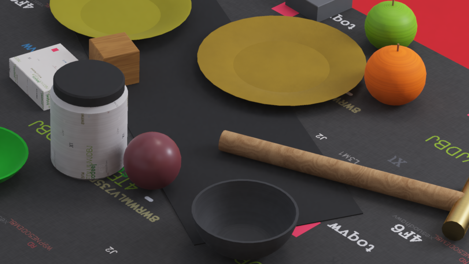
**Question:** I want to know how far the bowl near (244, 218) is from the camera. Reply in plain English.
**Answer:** Close to 2.25 m.

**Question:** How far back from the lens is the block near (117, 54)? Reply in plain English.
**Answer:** I'd estimate 2.45 m.

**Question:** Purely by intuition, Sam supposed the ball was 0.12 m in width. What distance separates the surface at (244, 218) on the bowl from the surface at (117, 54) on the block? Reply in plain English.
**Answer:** The distance is about 0.32 m.

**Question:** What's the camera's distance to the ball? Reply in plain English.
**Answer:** About 2.26 m from the camera.

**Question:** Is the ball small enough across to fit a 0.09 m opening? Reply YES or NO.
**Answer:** YES

